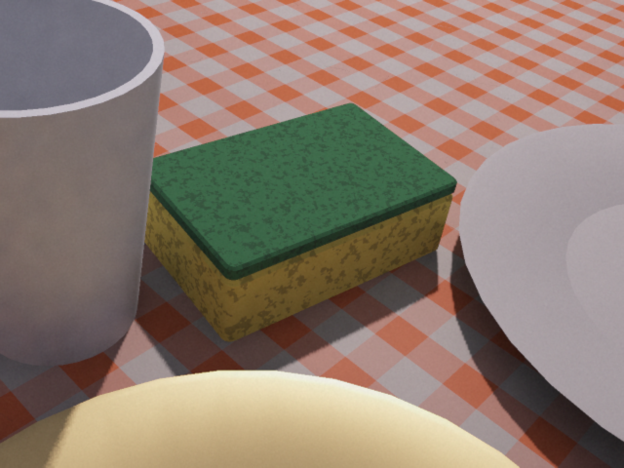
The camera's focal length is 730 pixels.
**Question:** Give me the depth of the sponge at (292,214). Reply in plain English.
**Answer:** I'd estimate 253 mm.

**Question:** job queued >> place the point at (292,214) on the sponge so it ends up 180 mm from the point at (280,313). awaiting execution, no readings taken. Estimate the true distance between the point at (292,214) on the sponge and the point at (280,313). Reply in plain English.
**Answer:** It's about 36 mm.

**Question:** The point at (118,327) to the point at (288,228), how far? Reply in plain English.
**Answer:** Looks like 65 mm.

